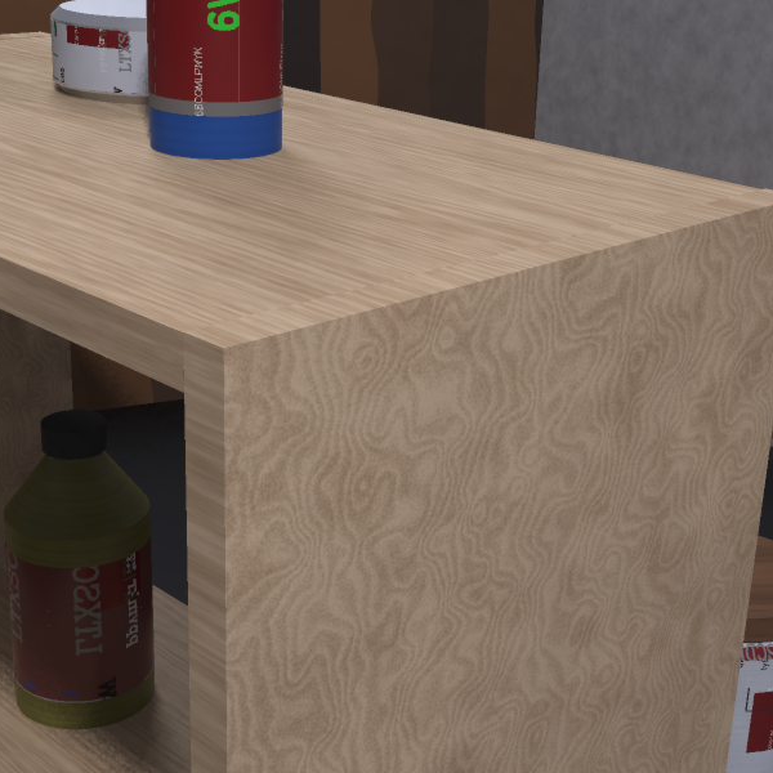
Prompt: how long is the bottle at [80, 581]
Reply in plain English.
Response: Roughly 15.4 centimeters at its longest.

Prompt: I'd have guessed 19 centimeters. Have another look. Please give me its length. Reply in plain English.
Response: That's around 15.4 centimeters.

